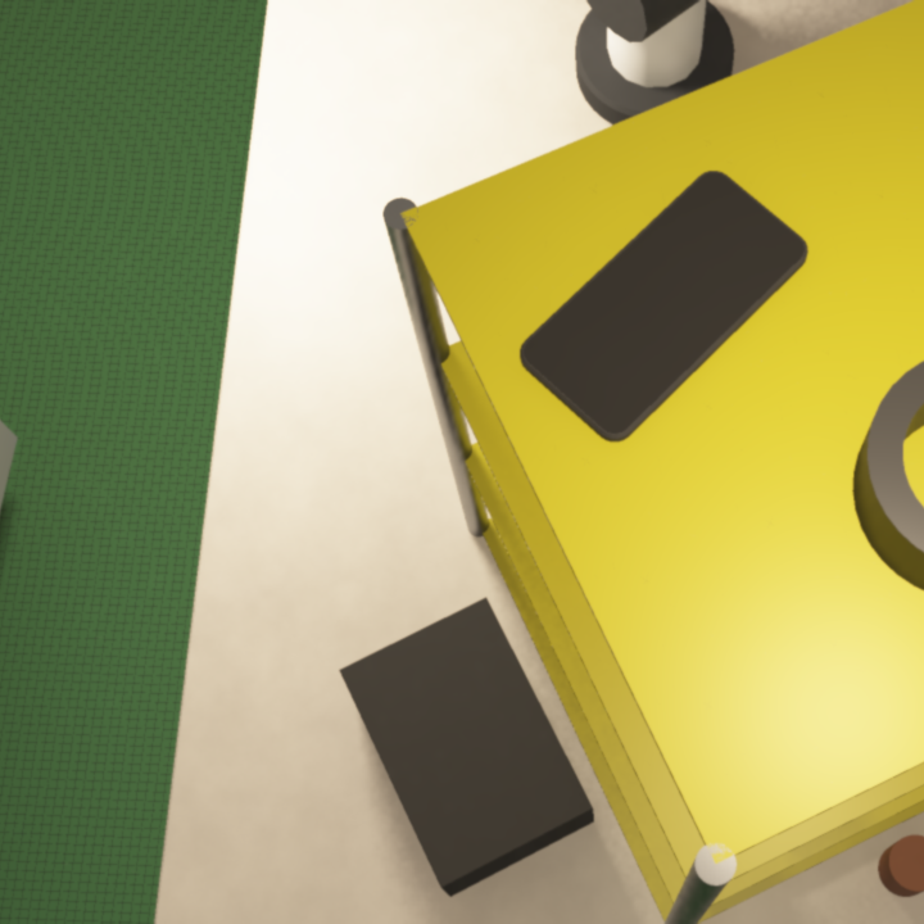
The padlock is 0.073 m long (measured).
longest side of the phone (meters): 0.144
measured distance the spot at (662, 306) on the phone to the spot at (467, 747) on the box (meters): 0.504
